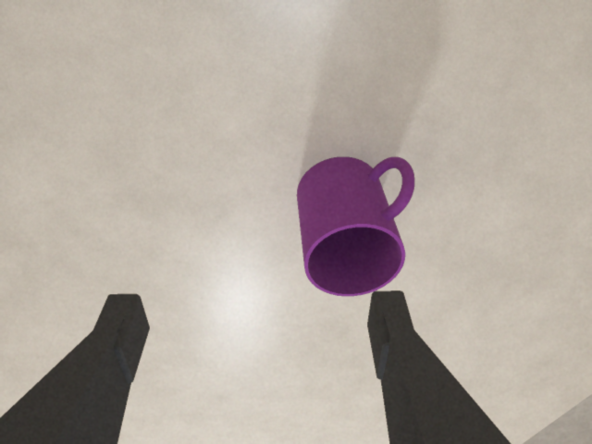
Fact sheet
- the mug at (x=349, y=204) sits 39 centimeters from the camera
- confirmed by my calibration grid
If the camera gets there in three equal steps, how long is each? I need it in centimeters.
13 centimeters.

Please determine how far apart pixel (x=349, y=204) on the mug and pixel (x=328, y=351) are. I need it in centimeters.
35.3 centimeters.

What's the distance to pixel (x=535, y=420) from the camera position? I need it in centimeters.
86.3 centimeters.

